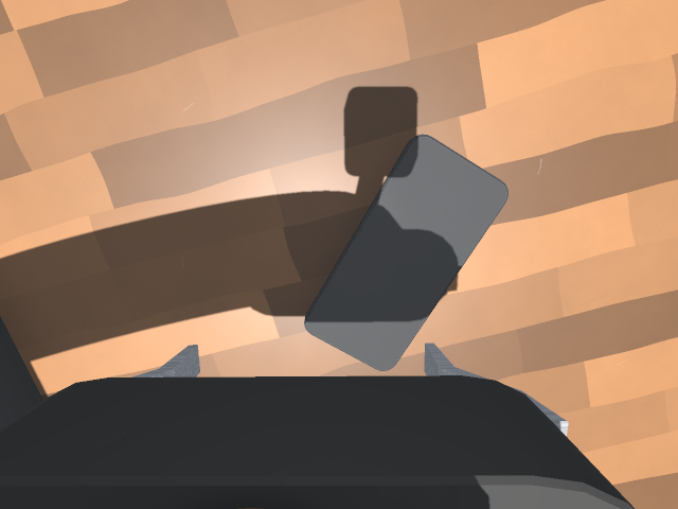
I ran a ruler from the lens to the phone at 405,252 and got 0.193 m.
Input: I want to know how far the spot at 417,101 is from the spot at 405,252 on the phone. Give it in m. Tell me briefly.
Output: 0.09 m
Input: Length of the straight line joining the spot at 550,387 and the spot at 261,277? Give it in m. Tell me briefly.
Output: 0.218 m
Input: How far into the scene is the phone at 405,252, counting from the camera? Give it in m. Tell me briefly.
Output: Depth: 0.193 m.
